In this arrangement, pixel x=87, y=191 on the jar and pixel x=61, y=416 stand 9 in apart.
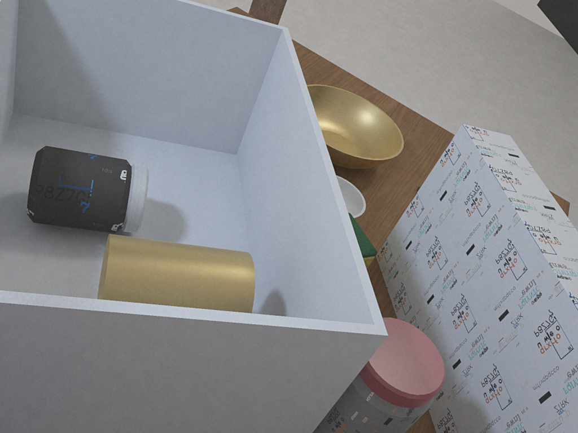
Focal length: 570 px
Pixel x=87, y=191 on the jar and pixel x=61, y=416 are 9 in apart.
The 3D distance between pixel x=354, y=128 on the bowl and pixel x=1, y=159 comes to 20 in.
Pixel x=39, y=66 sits 25 in from the camera.
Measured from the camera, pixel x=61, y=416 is 15 in away.
